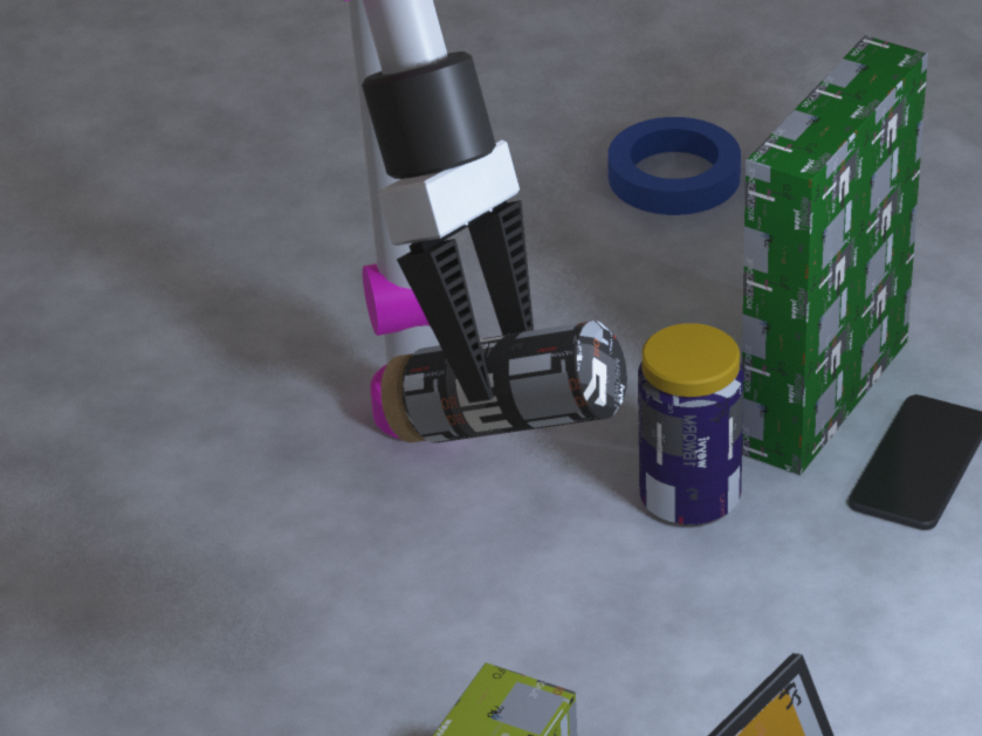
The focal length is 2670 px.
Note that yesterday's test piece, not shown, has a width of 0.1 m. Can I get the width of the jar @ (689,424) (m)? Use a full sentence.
For the jar @ (689,424), the width is 0.07 m.
